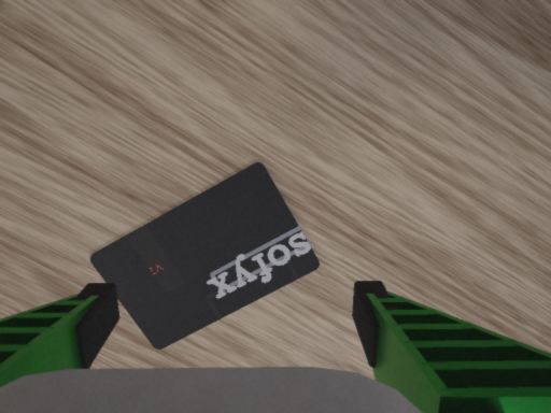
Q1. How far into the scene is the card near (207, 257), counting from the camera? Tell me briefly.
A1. Depth: 182mm.

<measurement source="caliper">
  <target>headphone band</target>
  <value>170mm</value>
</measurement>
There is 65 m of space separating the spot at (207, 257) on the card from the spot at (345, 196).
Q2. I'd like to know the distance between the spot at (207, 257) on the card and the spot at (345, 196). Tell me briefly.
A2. About 65mm, going by the photo. Is 65 m a typo?

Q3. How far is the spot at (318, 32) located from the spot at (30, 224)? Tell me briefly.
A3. Close to 141mm.

